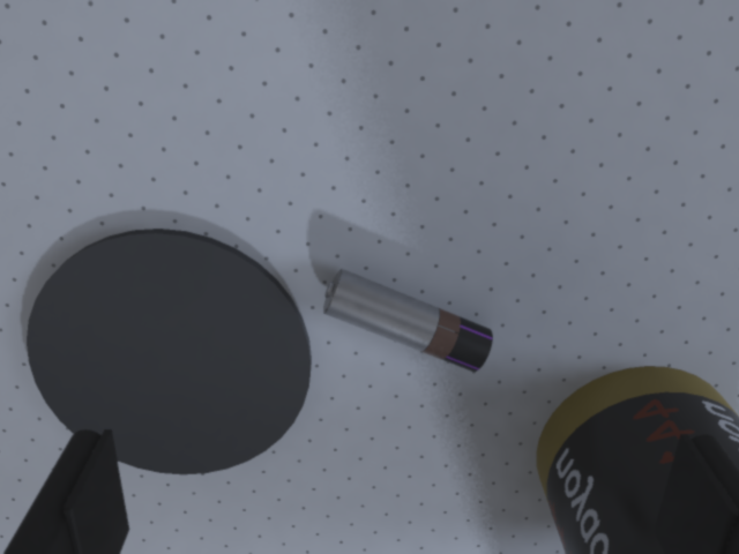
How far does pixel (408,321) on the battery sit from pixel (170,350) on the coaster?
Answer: 7.5 cm
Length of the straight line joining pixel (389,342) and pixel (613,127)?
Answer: 9.1 cm
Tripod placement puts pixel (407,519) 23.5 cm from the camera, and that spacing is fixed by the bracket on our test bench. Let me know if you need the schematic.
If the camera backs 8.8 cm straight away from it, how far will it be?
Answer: 32.3 cm
